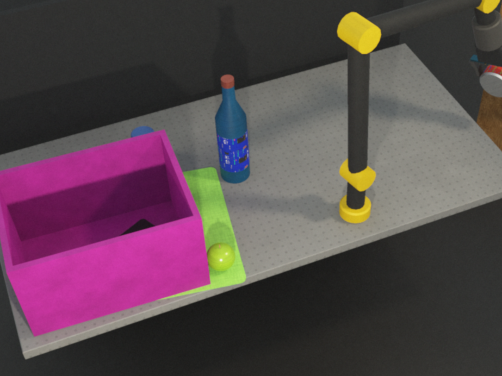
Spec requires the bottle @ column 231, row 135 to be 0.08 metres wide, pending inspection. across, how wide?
About 0.07 metres across.

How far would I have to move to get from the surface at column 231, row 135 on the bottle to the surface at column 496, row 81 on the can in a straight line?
Roughly 0.67 metres.

